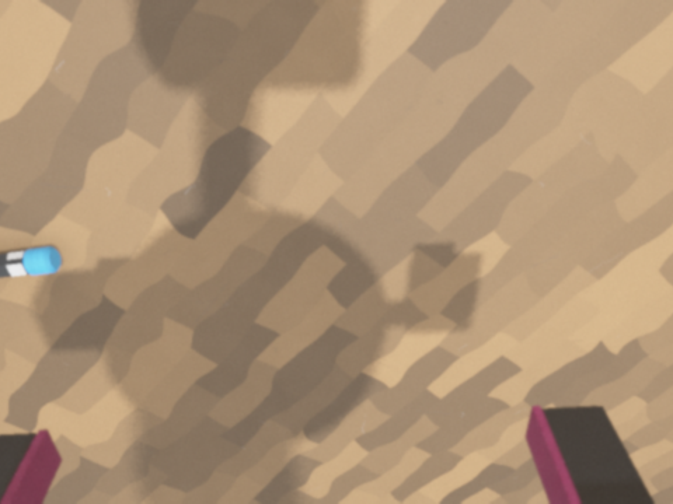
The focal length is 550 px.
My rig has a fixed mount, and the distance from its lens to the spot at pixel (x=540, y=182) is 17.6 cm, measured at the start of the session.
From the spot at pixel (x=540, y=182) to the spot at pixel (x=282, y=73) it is 8.8 cm.
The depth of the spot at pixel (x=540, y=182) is 17.6 cm.
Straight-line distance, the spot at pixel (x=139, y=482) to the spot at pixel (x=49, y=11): 19.5 cm.
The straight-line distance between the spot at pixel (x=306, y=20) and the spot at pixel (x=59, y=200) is 9.4 cm.
